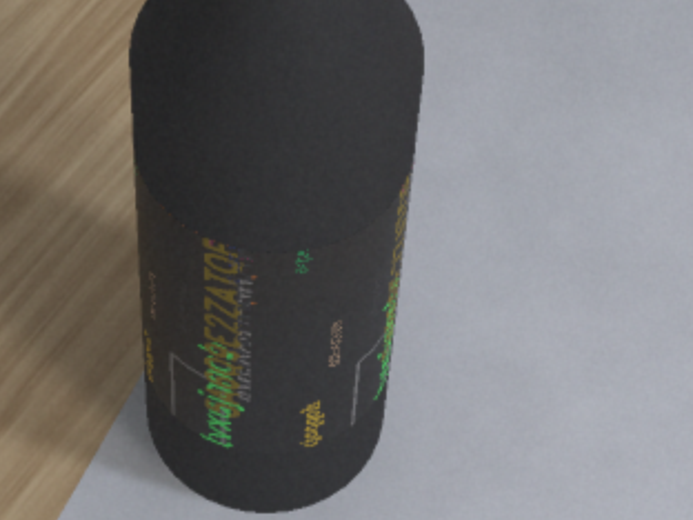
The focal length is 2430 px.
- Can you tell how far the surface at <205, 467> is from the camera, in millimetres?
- about 743 mm
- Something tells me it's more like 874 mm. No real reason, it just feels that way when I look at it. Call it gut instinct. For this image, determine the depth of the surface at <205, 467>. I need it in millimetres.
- about 743 mm
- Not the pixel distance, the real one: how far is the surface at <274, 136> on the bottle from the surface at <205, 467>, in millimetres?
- about 176 mm
